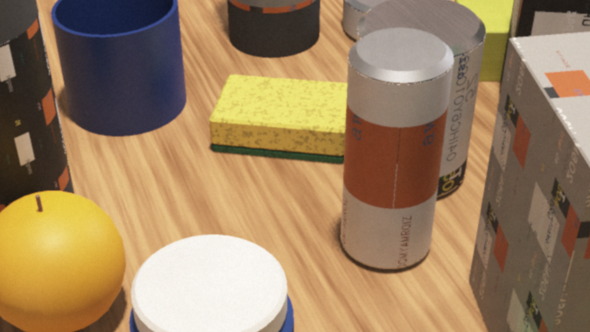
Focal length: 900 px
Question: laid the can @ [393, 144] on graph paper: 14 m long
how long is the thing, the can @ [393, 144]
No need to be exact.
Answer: That 14 m doesn't fit this picture. I'd estimate 14 centimeters.

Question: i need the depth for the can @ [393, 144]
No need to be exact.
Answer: About 47 centimeters.

